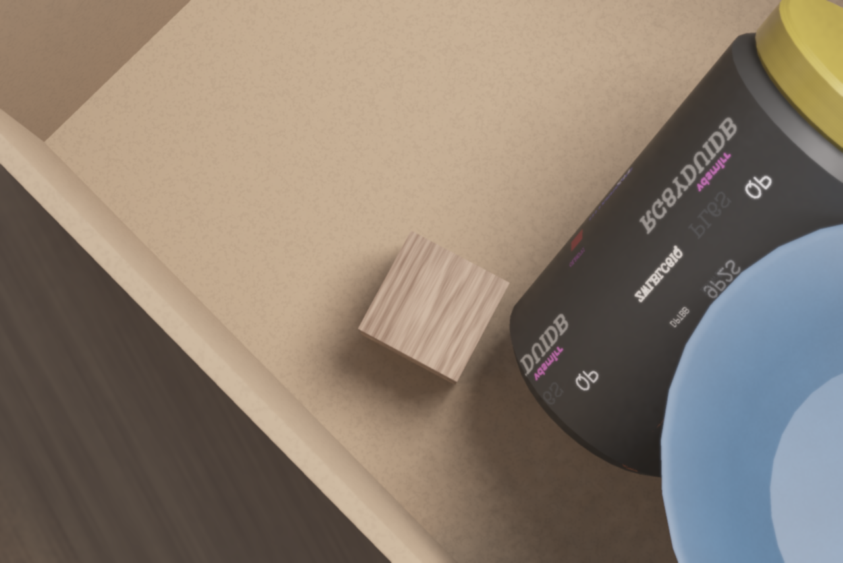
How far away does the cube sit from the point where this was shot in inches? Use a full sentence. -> The camera sees the cube at a depth of 22.9 inches.
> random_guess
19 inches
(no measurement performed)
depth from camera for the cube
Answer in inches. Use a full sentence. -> Seen from the camera, the cube lies at a depth of 22.9 inches.
